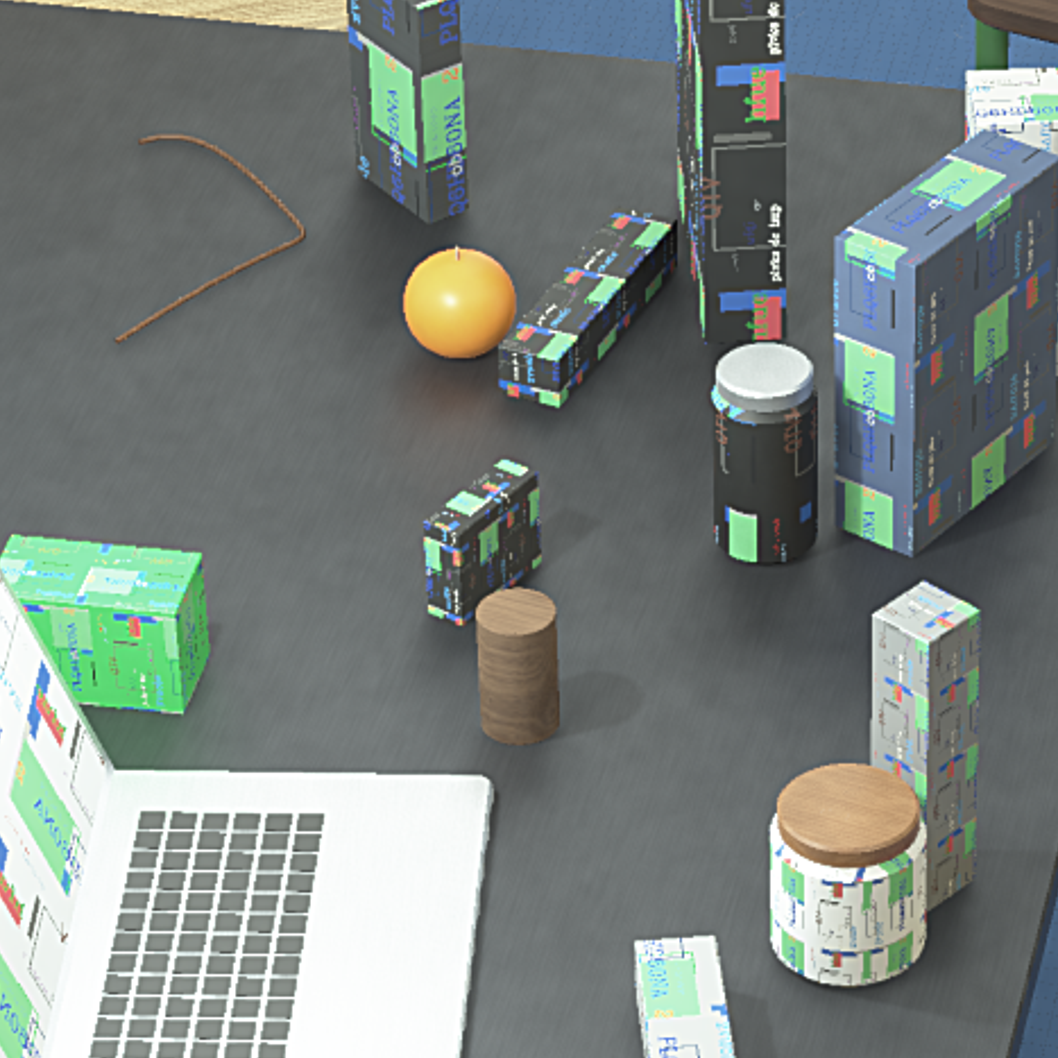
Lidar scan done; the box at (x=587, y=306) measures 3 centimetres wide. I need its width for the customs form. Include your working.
Real size: about 3.0 cm (from the question)
So the width is 3.0 cm.
